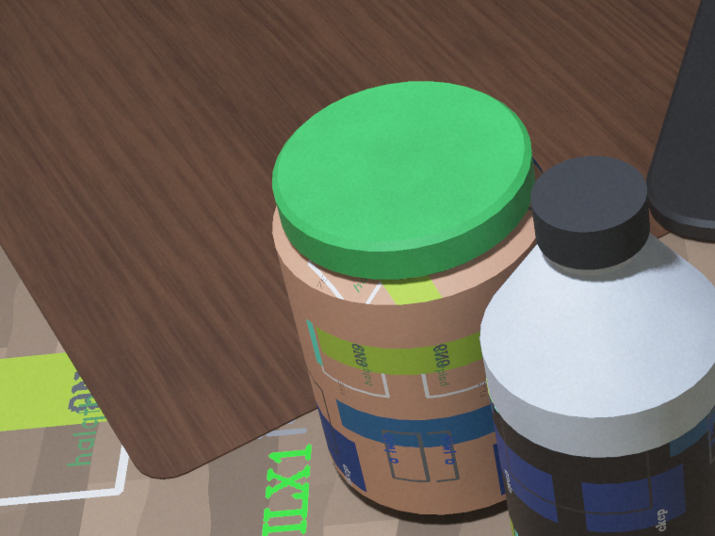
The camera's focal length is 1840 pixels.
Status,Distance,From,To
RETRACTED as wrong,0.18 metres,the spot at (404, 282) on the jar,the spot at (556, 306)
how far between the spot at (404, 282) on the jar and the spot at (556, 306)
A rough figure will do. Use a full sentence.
The straight-line distance between the spot at (404, 282) on the jar and the spot at (556, 306) is 0.07 metres.
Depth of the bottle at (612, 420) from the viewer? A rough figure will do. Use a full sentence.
The z-distance from the camera to the bottle at (612, 420) is 0.48 metres.
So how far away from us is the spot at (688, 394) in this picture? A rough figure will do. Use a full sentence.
The spot at (688, 394) is at a depth of 0.48 metres.
